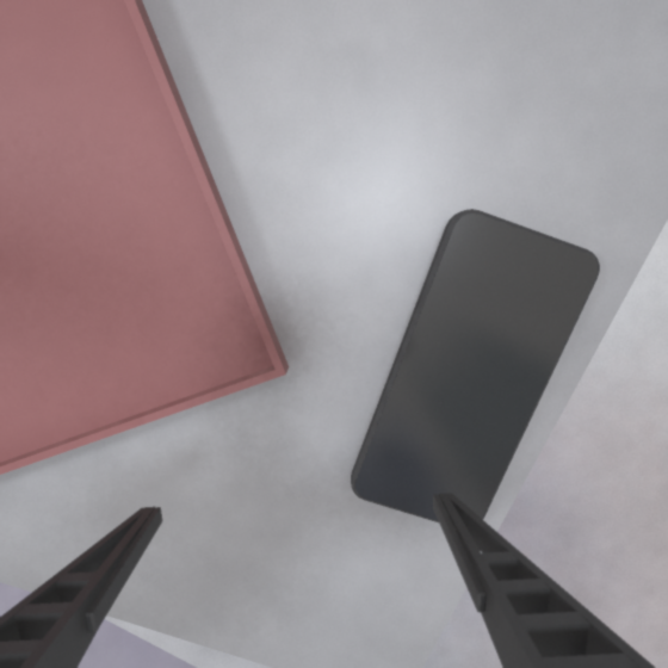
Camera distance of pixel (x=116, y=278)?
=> 169 millimeters.
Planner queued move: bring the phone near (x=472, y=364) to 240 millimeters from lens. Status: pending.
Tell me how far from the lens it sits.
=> 171 millimeters.
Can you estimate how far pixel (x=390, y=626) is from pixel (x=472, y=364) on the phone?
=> 156 millimeters.
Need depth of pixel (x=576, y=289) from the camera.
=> 165 millimeters.
